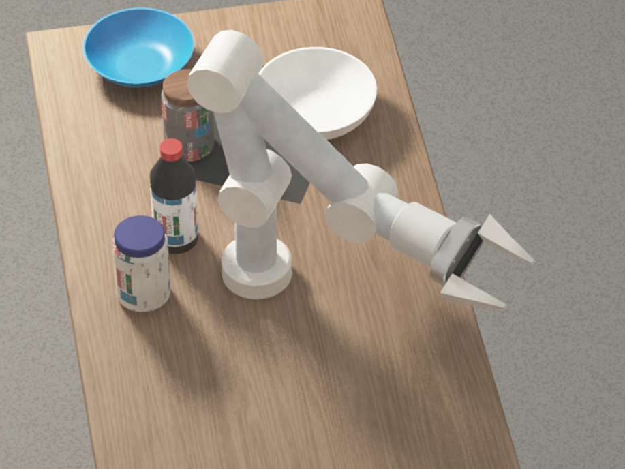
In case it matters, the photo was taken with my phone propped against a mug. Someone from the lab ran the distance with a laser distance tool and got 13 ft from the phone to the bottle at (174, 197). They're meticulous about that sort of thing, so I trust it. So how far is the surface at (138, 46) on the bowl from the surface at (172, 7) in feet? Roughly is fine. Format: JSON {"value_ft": 5}
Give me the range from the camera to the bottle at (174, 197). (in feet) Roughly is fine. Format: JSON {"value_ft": 13}
